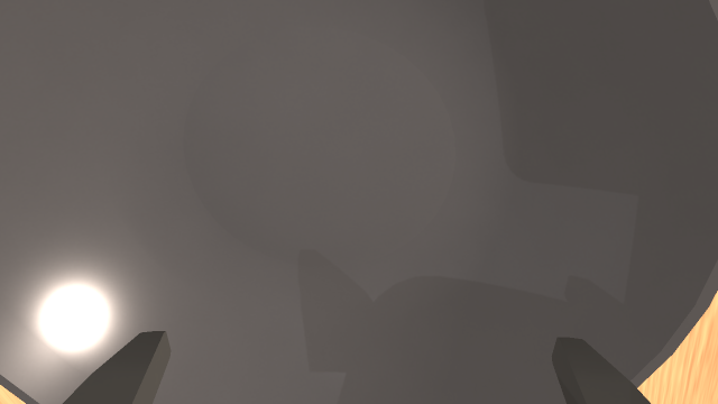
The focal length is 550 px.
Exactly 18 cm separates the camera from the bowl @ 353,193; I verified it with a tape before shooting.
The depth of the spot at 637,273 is 15 cm.
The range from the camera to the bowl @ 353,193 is 18 cm.
